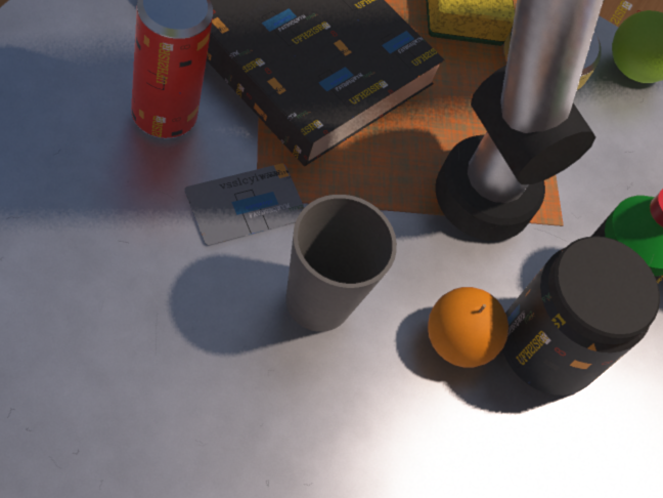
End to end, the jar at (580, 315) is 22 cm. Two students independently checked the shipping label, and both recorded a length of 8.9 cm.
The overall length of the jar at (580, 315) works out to 22 cm.
